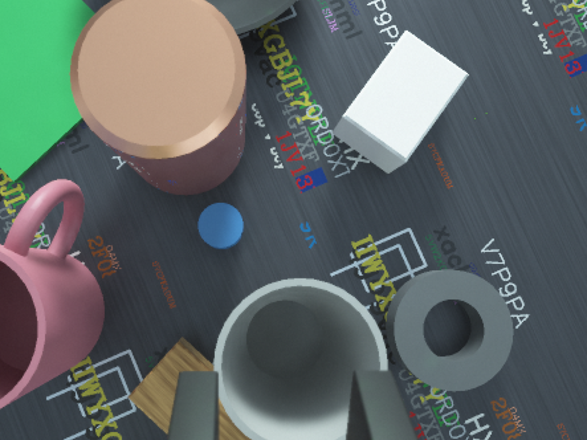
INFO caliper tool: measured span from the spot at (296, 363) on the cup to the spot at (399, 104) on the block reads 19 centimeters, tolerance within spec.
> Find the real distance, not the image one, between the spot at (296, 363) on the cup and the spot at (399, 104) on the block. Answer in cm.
19 centimeters
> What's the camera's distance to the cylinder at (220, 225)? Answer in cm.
41.7 centimeters
